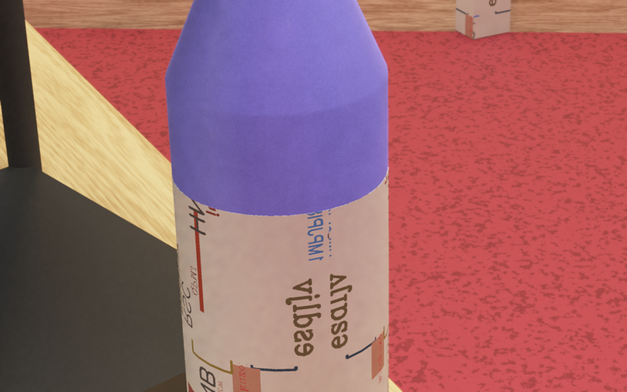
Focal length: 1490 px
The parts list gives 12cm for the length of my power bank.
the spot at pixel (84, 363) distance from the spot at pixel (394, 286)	144.4cm
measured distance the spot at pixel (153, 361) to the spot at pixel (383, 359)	16cm
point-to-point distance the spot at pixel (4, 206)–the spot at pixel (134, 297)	13.2cm
